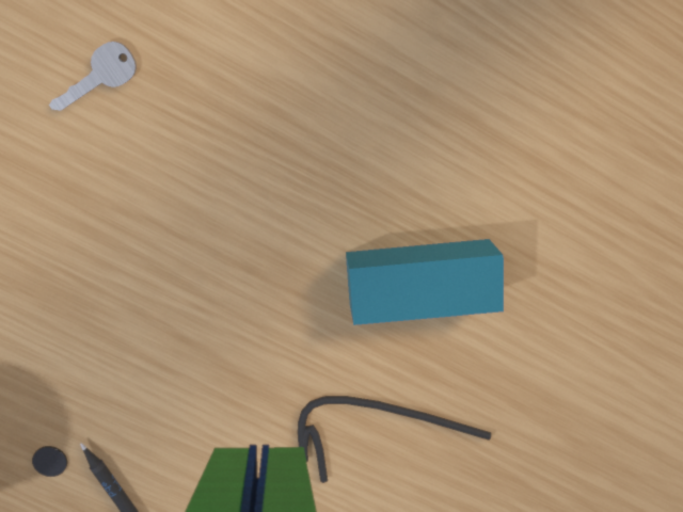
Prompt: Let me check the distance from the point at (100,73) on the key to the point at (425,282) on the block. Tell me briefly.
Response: About 17.8 cm apart.

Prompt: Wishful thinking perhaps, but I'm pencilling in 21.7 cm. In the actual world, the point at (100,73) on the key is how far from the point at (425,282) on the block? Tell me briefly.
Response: Close to 17.8 cm.

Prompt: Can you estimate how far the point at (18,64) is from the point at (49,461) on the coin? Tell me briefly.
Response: About 21.1 cm apart.

